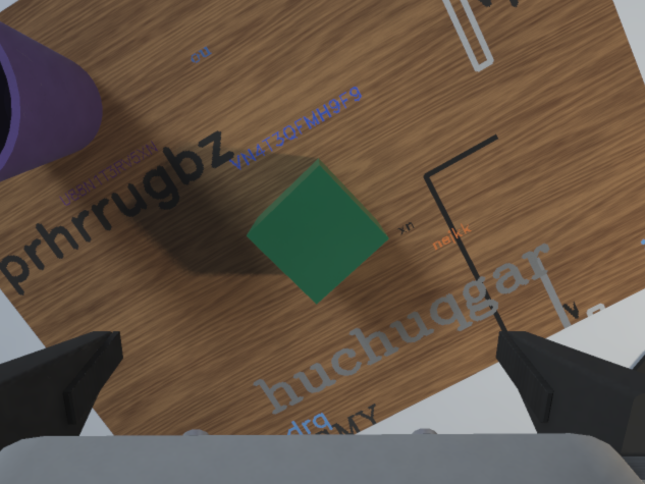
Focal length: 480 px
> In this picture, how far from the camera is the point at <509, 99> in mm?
Somewhere near 256 mm.
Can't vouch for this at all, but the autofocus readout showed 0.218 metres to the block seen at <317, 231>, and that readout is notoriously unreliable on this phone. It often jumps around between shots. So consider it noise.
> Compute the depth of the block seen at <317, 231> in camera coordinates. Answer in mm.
Looks like 223 mm.
